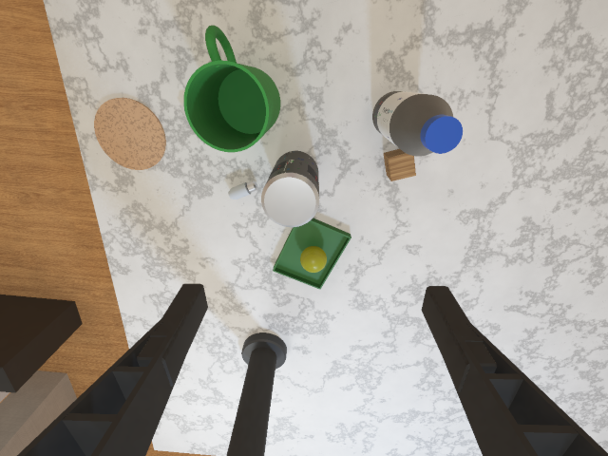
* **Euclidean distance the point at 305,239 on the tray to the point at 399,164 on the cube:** 19 centimetres
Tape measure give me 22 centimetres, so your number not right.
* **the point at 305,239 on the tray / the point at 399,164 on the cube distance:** 22 centimetres
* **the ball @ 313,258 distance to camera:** 54 centimetres
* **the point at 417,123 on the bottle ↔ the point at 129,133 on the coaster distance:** 45 centimetres
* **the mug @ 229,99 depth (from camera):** 47 centimetres
